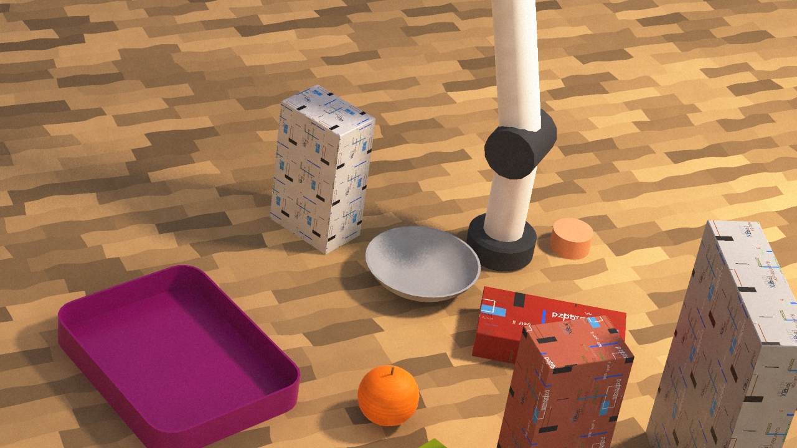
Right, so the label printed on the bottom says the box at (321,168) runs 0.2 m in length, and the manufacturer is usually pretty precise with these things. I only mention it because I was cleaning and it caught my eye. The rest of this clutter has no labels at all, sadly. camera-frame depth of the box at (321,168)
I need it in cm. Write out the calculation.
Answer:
Physical span = 20.0 cm, as given
Edges: (309, 244), (331, 92)
Span in pixels = √((331 − 309)² + (244 − 92)²) = 154 px
Focal length ≈ 1640 px
Depth = focal length × physical span ÷ span in pixels = 1640 × 20.0 ÷ 154 = 213.0 cm
